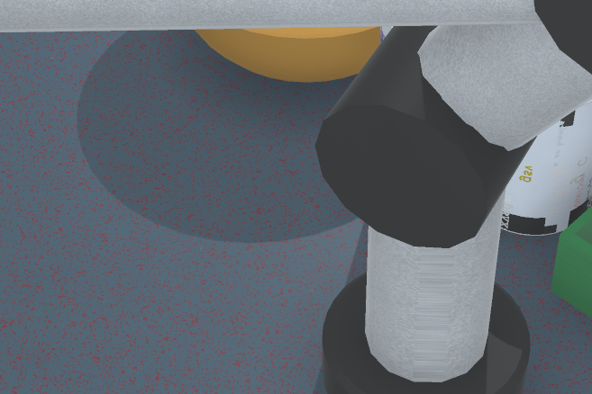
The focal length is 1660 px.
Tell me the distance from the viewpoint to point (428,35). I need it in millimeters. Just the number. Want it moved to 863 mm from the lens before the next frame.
724
